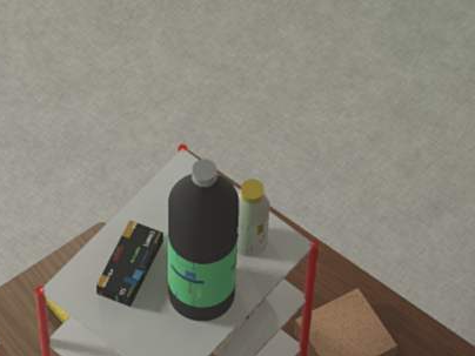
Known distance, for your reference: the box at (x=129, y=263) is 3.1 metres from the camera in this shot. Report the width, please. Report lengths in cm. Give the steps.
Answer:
Distance from the camera = 310.0 cm (from the question)
Opposite edges: (112, 254), (147, 272)
Span in pixels = sqrt((147 - 112)**2 + (272 - 254)**2) = 39 px
Focal length ~ 2400 px
Real span = distance from the camera * span in pixels / focal length = 310.0 * 39 / 2400 = 5.0 cm
